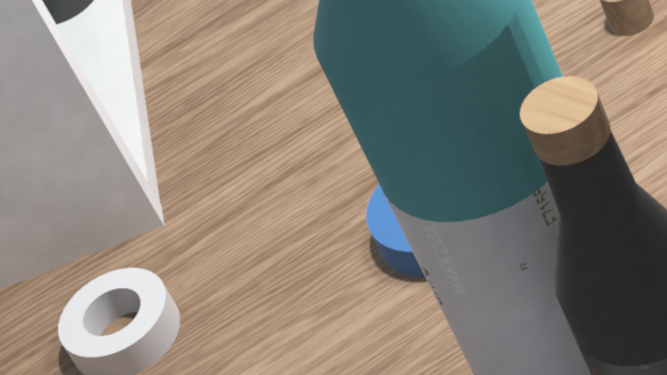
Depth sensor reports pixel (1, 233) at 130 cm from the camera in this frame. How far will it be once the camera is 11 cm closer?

119 cm

